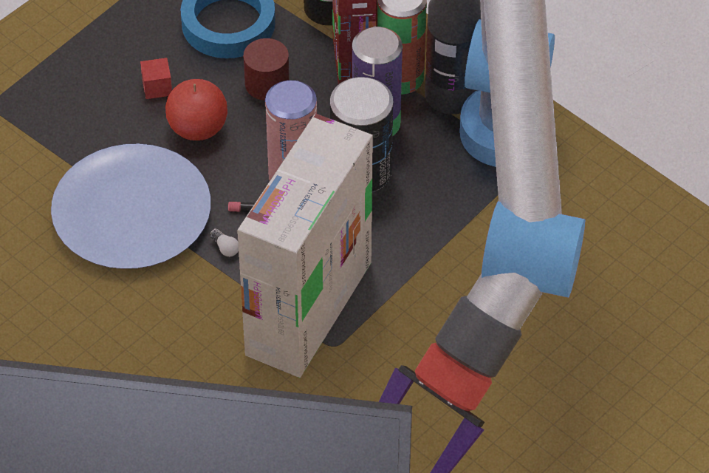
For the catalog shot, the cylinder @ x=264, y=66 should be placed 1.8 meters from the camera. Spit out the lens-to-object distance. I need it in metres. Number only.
2.6
